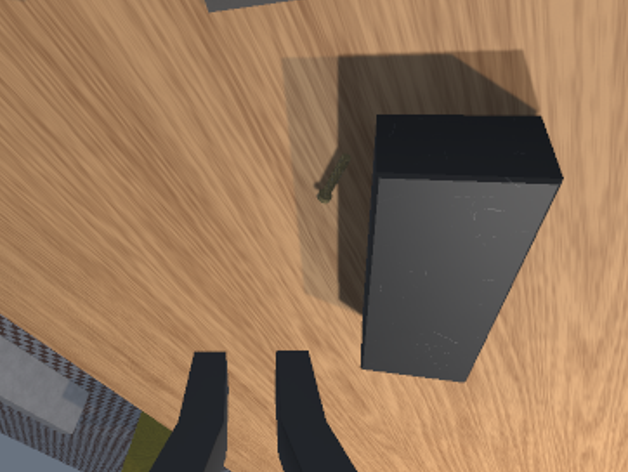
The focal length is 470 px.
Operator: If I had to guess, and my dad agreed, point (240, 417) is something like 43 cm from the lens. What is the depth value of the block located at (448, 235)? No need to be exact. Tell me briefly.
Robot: About 17 cm from the camera.
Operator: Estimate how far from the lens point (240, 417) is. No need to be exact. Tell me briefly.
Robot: Approximately 46 cm.
